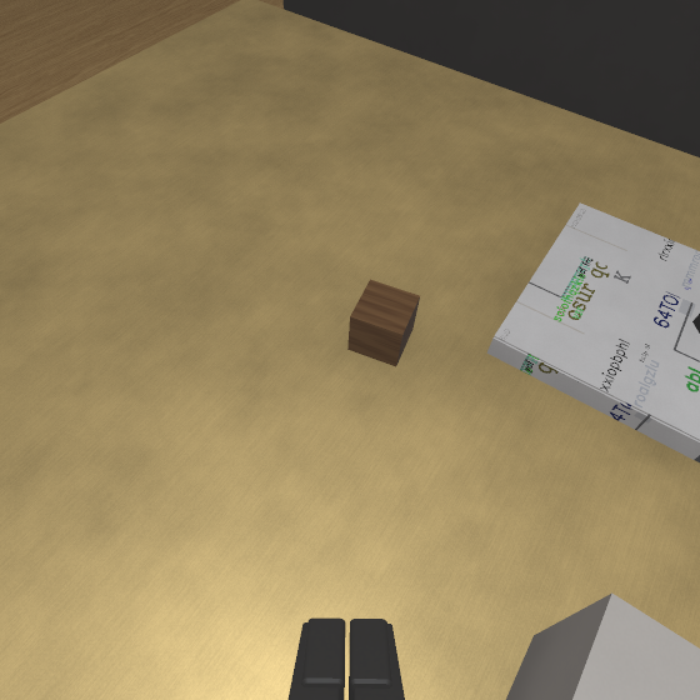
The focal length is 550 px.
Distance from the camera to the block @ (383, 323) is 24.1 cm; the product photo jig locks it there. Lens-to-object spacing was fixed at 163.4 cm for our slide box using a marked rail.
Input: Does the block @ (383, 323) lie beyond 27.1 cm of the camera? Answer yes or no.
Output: no
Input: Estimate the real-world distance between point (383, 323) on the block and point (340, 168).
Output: 14.7 cm
